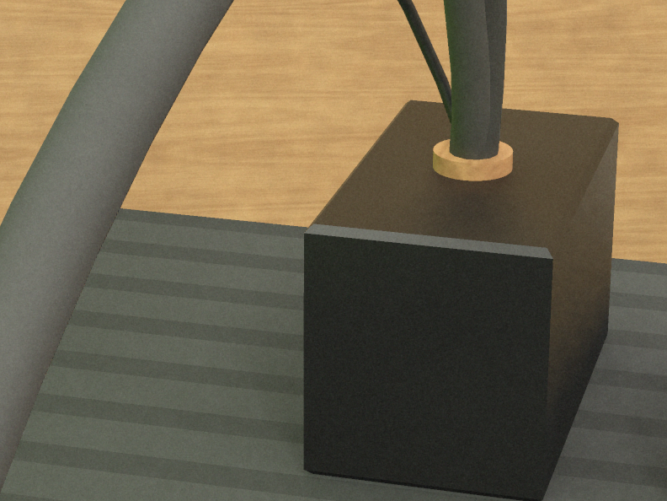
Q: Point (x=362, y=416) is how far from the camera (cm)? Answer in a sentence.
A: The scene depth at point (x=362, y=416) is 59.1 cm.
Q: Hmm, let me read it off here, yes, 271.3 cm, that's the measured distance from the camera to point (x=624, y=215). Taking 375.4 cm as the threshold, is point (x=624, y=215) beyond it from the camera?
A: no
